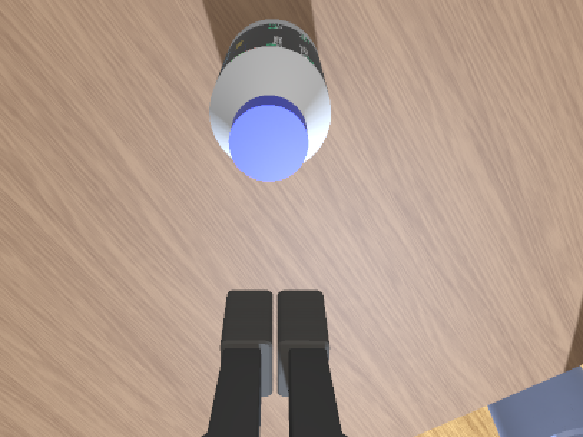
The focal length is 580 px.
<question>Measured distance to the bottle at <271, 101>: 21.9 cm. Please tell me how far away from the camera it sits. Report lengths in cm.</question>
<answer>21.9 cm</answer>
